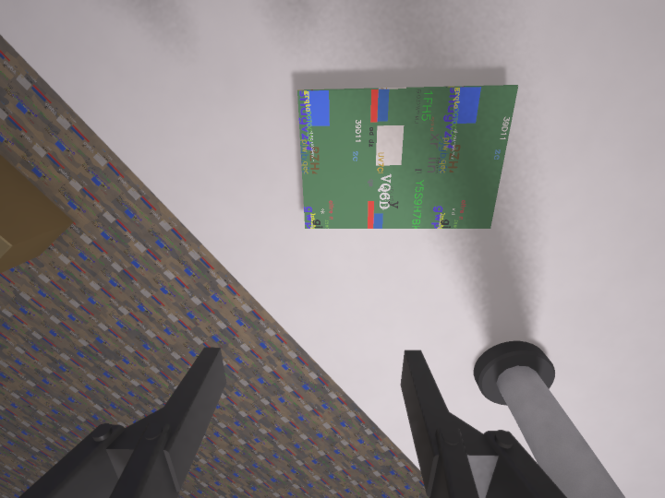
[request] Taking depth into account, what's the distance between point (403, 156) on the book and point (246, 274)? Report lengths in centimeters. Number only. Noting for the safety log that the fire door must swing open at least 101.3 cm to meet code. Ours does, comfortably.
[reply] 21.6
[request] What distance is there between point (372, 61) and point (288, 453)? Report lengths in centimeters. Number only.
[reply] 201.4
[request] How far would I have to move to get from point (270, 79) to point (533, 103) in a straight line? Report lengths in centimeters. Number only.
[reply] 23.7
